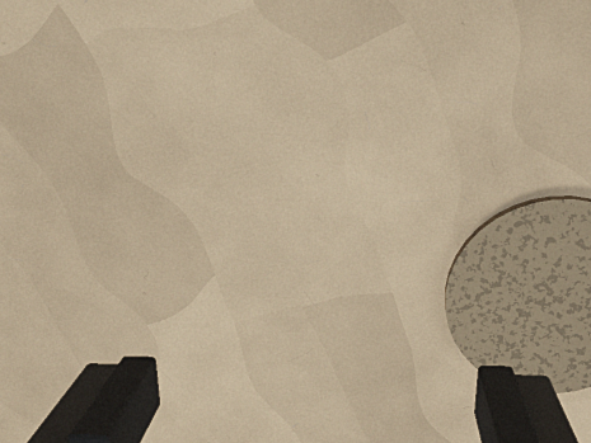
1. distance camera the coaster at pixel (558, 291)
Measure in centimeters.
23.2
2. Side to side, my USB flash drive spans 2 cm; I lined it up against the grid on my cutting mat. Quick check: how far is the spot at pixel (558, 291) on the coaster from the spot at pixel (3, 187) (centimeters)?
21.9
